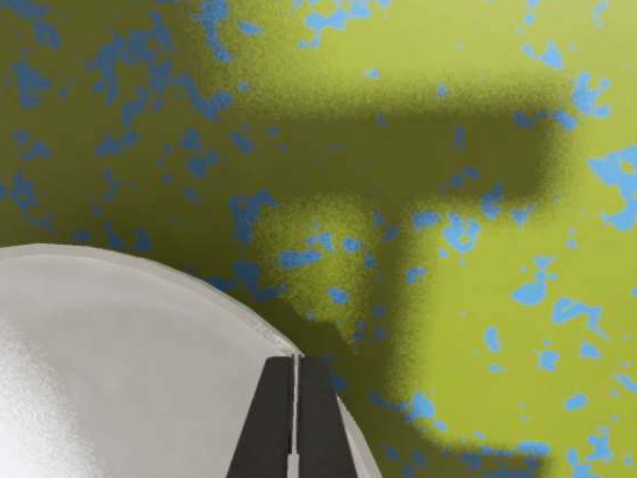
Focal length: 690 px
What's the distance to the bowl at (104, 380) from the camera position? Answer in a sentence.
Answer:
The camera sees the bowl at (104, 380) at a depth of 22.2 cm.
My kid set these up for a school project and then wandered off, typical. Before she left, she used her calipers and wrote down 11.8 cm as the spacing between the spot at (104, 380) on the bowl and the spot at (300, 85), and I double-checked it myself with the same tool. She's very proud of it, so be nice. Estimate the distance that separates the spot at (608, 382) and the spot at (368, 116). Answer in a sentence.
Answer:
Going straight from the spot at (608, 382) to the spot at (368, 116) covers 9.4 cm.
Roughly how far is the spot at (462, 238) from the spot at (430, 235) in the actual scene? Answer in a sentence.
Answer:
A string stretched from the spot at (462, 238) to the spot at (430, 235) would measure 0.8 cm.
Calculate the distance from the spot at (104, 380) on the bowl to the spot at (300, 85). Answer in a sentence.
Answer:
As the crow flies, the spot at (104, 380) on the bowl to the spot at (300, 85) is 11.8 cm.
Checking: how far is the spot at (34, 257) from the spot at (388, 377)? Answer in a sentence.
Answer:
The direct distance between the spot at (34, 257) and the spot at (388, 377) works out to 10.1 cm.
